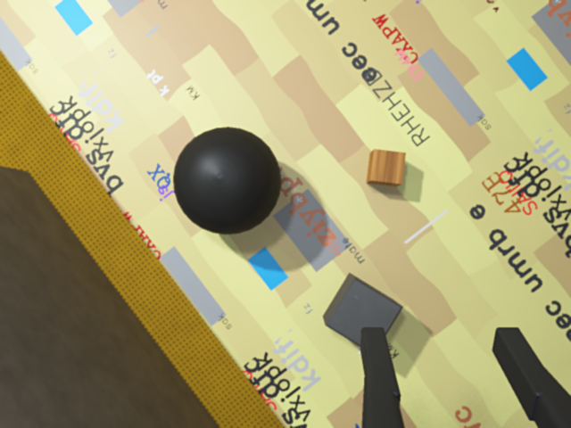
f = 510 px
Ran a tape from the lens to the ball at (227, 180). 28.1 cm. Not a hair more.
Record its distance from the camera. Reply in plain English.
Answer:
It's 28.1 cm away.
